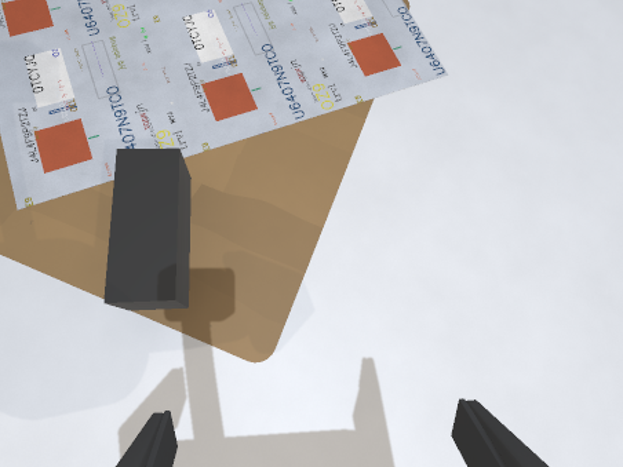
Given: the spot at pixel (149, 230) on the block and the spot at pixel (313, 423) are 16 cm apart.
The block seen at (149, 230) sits 20.5 cm from the camera.
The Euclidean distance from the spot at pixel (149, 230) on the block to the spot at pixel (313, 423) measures 16 cm.
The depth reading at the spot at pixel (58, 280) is 22.7 cm.
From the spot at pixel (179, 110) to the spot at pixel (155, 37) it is 7.7 cm.
